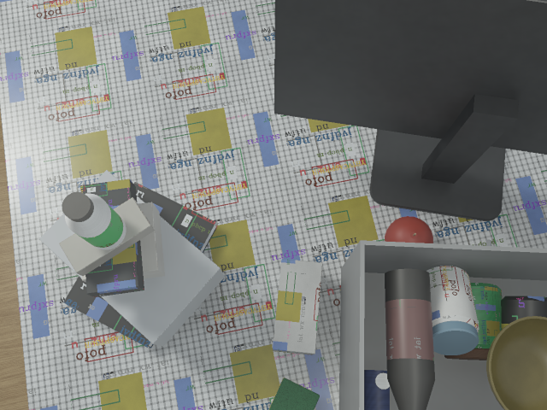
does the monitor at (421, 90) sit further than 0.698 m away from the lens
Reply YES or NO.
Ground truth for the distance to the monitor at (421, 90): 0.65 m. NO
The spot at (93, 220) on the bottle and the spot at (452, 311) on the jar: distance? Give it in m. A string stretched from the spot at (93, 220) on the bottle to the spot at (452, 311) on the jar would measure 0.397 m.
